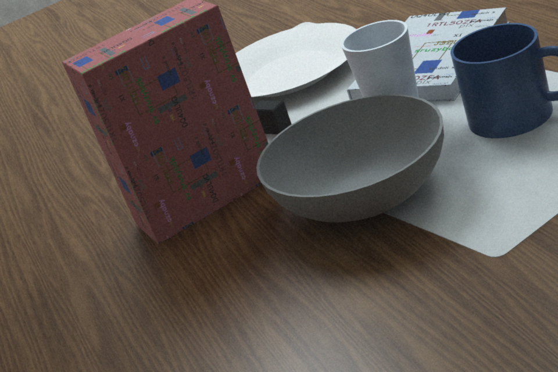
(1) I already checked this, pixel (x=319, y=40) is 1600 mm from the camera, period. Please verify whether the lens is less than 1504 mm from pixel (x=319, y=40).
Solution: no
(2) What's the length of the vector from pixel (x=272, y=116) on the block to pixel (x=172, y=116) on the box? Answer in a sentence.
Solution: It comes to 215 mm.
